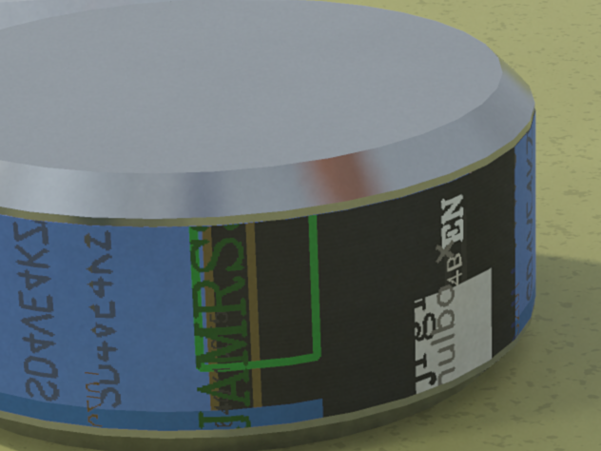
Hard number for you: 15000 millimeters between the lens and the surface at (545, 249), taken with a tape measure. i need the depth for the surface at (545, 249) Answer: Roughly 350 millimeters. The 15000 millimeters figure must have the wrong number or unit.
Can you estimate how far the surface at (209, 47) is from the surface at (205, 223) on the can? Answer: ~56 millimeters
